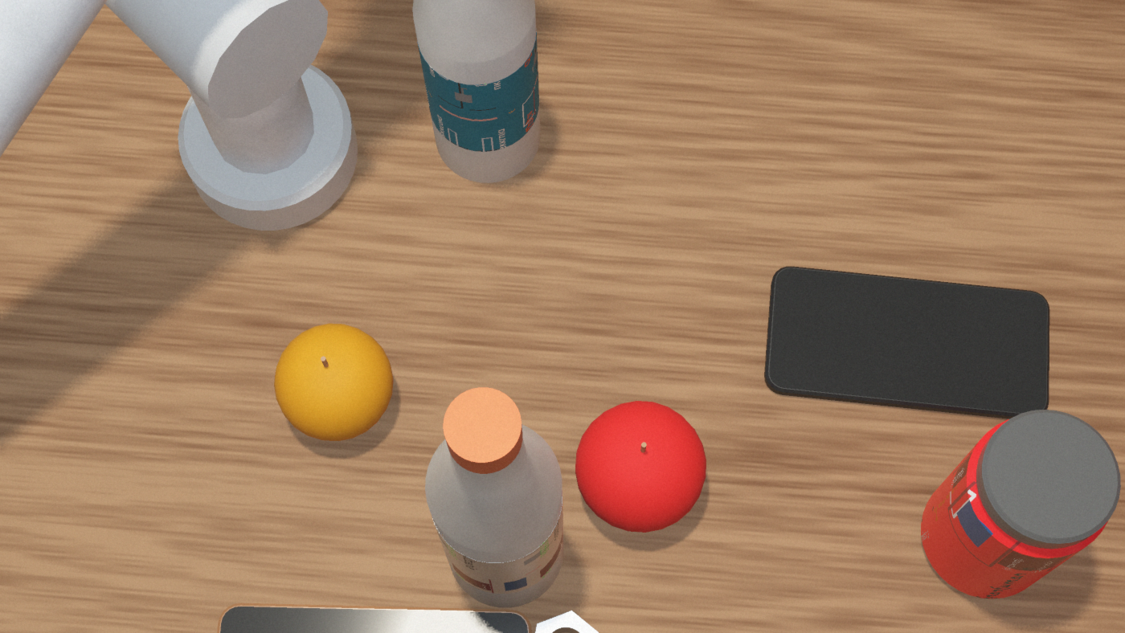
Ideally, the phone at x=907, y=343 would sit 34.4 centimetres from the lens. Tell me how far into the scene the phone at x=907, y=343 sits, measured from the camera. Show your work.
Physical size ≈ 15.0 cm
Edges: (768, 329), (1049, 357)
Size in pixels = sqrt((1049 - 768)^2 + (357 - 329)^2) = 282 px
Focal length ≈ 1600 px
Depth = focal length * physical size / size in pixels = 1600 * 15.0 / 282 = 85.1 cm
